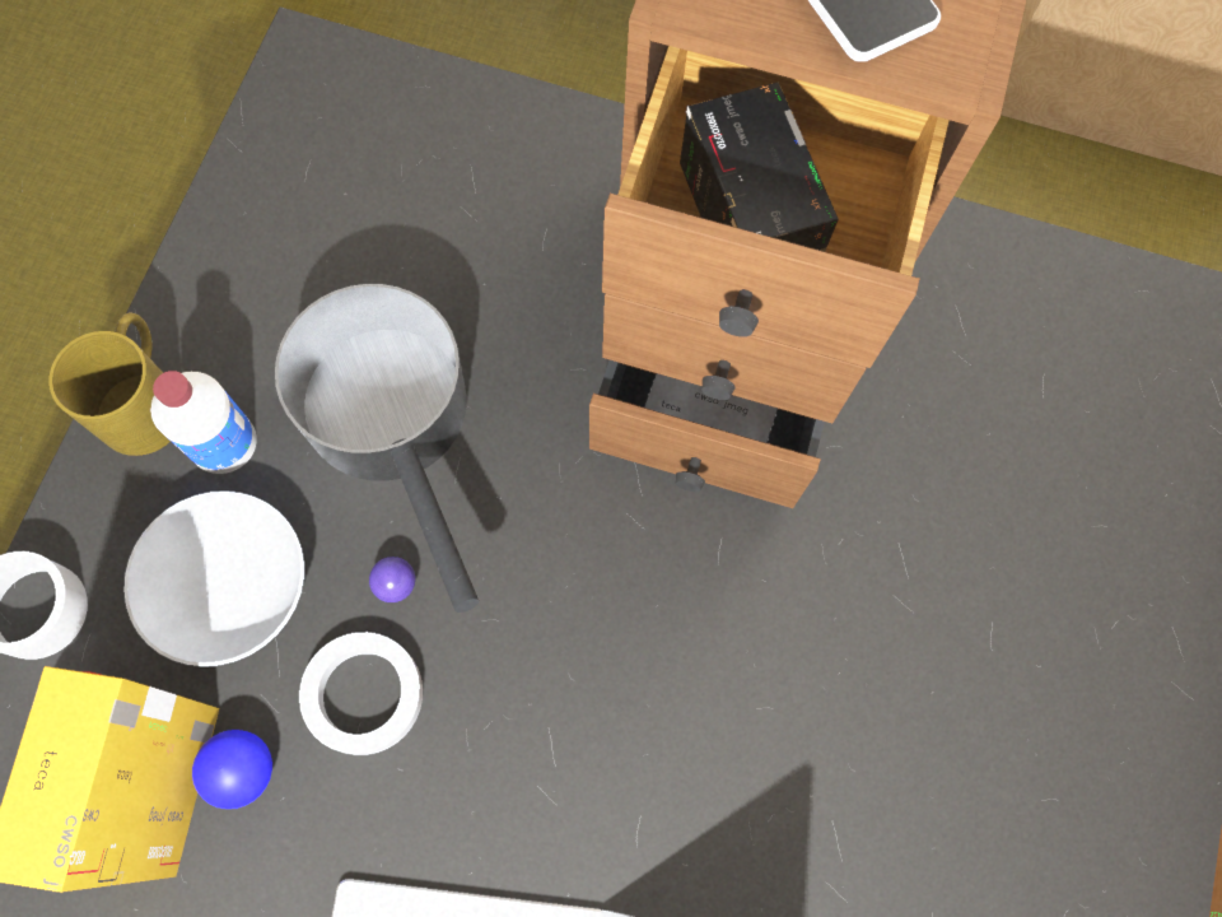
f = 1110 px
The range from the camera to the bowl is 1057 millimetres.
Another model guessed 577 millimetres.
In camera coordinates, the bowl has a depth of 1057 millimetres.
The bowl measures 162 millimetres across.
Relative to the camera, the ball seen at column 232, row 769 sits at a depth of 944 millimetres.
